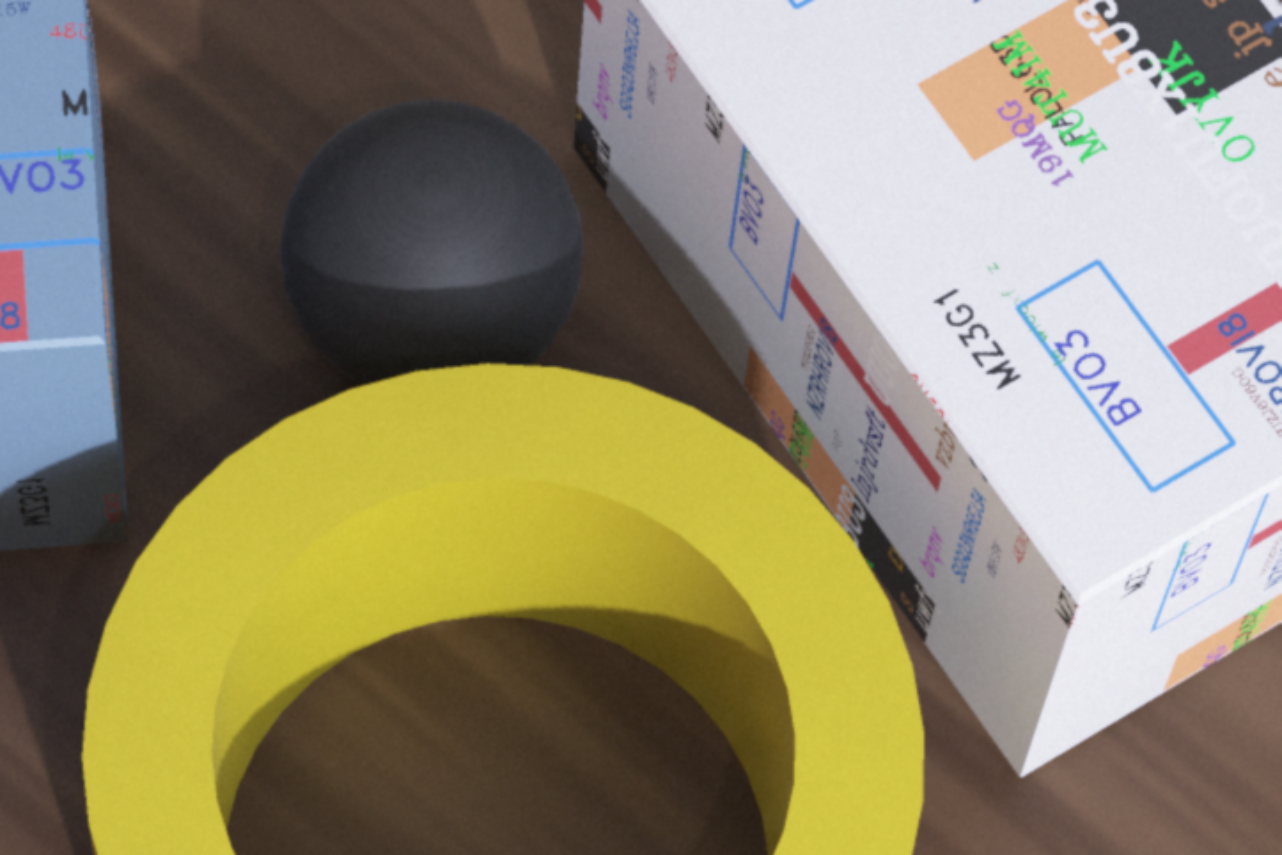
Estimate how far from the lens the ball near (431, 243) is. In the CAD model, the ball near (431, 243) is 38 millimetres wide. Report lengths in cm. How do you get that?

True size ≈ 3.8 cm (from the question)
Edges: (282, 256), (578, 219)
Size in the image = √((578 - 282)² + (256 - 219)²) = 298 px
Focal length ≈ 5020 px
Depth = focal length × true size / size in the image = 5020 × 3.8 / 298 = 64.0 cm
